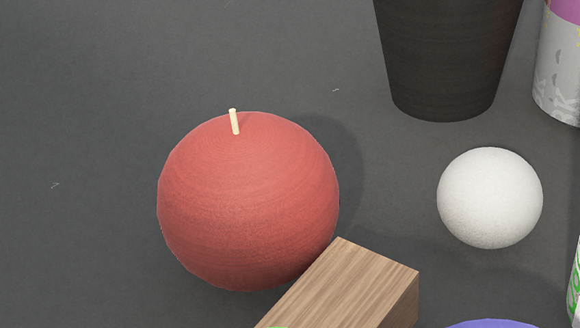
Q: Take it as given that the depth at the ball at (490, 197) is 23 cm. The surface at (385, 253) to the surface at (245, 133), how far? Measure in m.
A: 0.075 m
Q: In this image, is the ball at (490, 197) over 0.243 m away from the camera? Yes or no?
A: no
